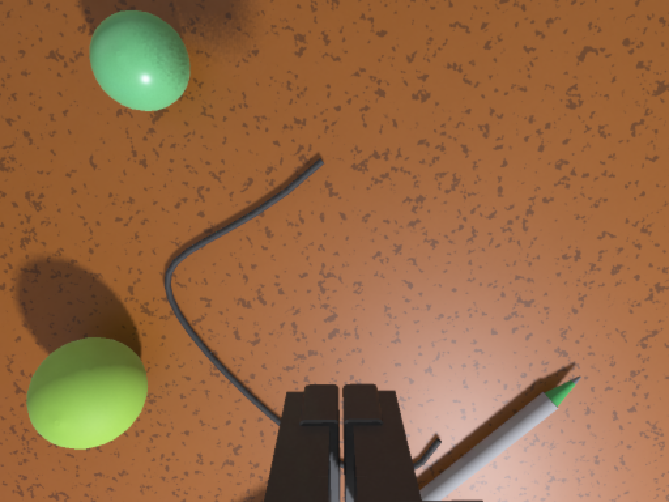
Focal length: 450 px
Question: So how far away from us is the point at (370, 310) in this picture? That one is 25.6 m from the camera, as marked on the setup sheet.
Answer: About 25.6 centimeters, going by the photo. Is 25.6 m a typo?

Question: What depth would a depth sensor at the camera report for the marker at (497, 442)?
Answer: 26.2 centimeters

